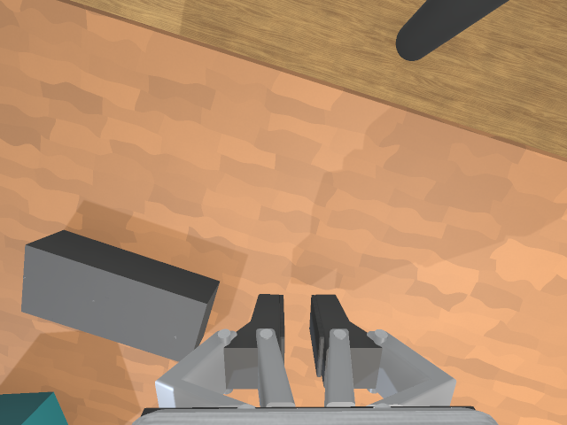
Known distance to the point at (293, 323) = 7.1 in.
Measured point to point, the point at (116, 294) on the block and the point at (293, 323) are 4.3 in apart.
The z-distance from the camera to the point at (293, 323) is 7.1 in.
